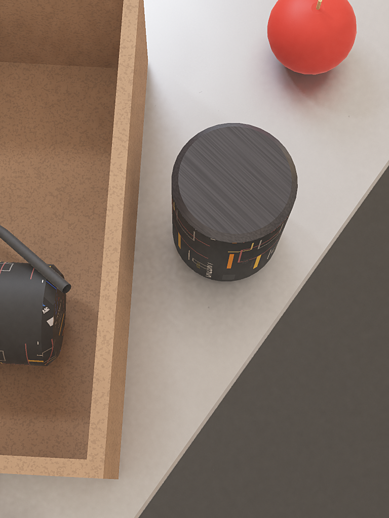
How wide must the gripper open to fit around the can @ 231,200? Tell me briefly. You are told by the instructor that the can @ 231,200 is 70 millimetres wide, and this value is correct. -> 70 millimetres wide.
